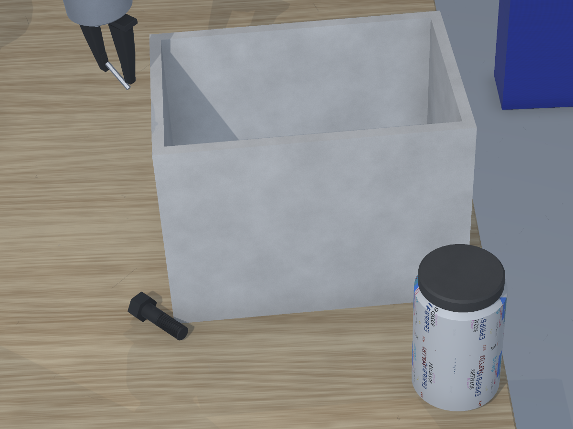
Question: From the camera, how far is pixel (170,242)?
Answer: 1.34 metres.

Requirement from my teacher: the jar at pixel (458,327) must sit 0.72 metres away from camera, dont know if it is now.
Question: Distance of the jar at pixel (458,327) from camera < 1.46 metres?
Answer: Yes.

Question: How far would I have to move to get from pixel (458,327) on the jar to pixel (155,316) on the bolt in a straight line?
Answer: 0.33 metres.

